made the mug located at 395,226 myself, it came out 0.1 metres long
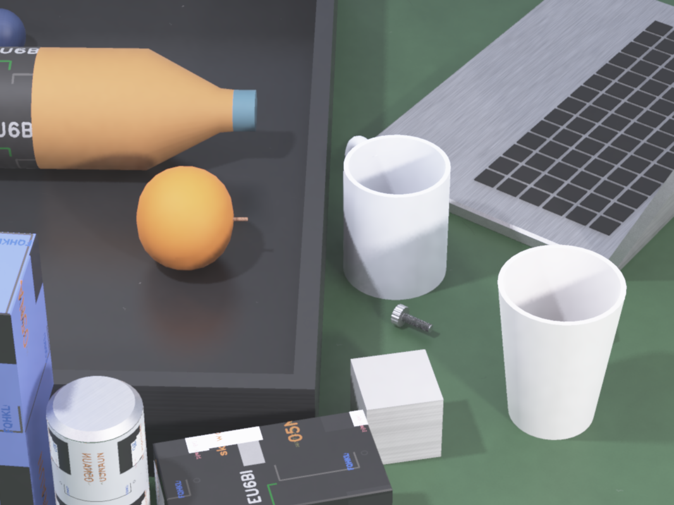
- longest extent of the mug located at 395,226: 0.1 metres.
